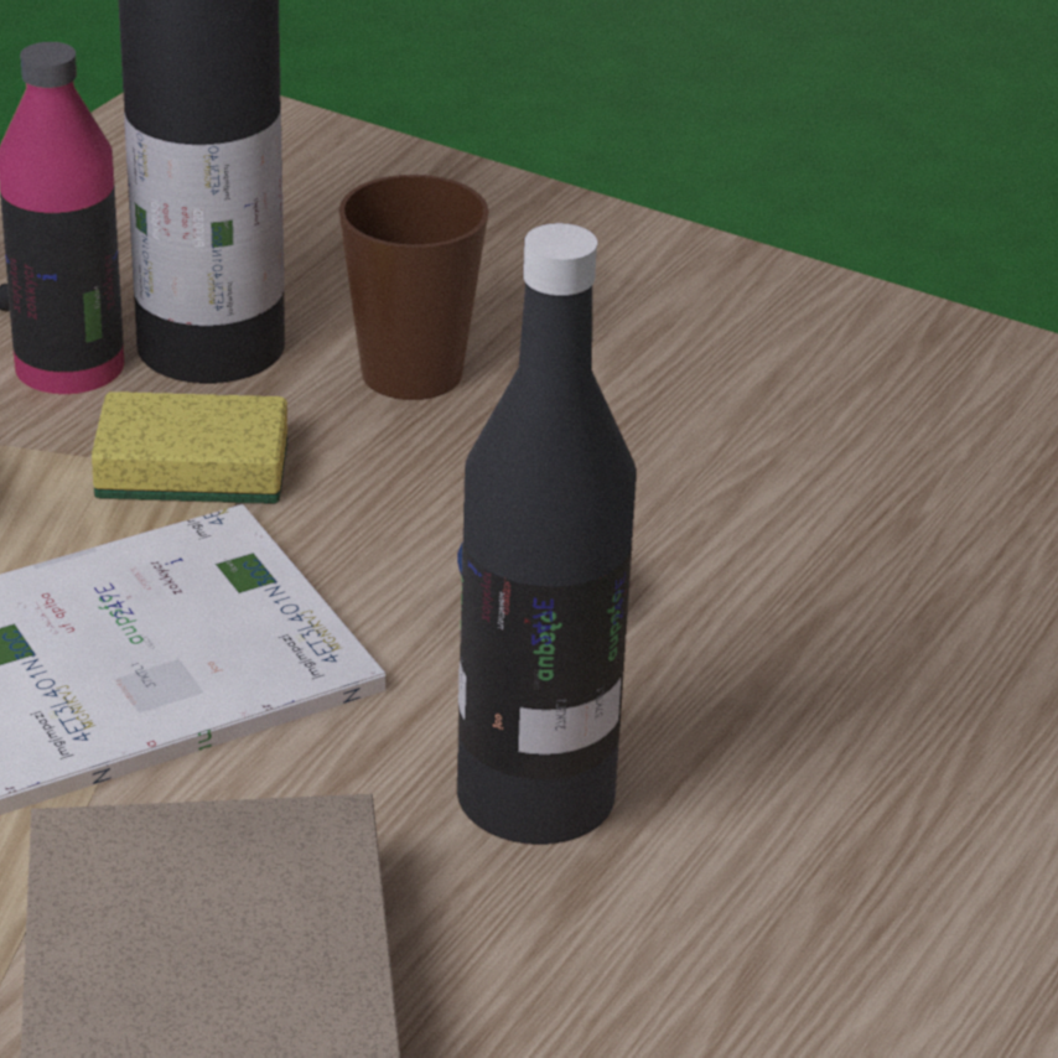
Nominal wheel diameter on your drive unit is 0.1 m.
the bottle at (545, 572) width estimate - 0.07 m
